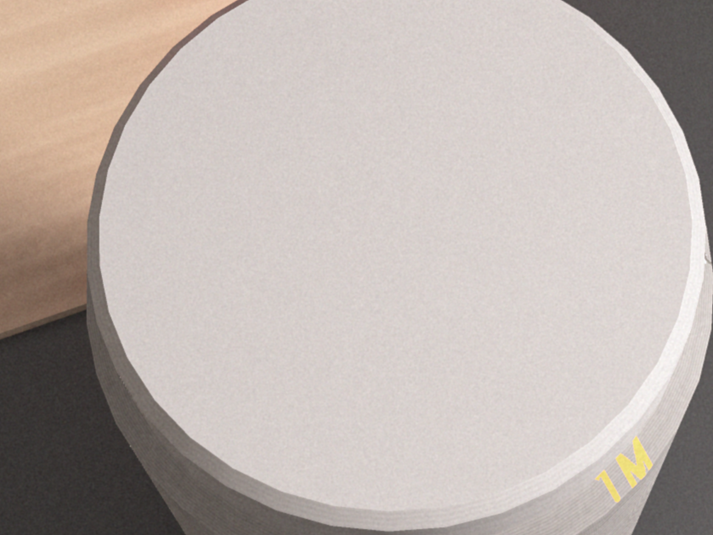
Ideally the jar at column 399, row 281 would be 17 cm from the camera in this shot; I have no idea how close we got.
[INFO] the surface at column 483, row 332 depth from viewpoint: 22.1 cm.
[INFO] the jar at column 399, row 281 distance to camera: 22.4 cm.
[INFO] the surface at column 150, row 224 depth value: 22.9 cm.
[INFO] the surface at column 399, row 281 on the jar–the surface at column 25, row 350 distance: 15.3 cm.
